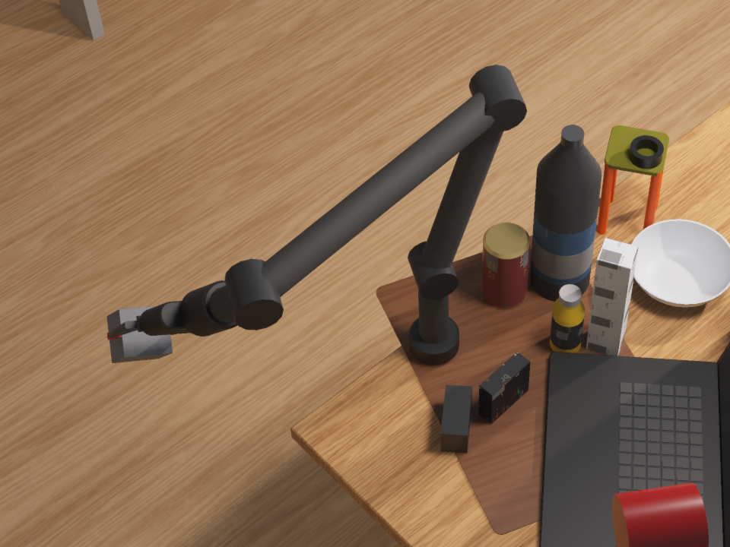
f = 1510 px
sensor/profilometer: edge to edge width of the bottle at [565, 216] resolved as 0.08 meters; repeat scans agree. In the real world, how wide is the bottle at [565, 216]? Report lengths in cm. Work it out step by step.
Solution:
True size ≈ 8.0 cm (your figure)
No estimate is needed, so the answer is 8.0 cm.
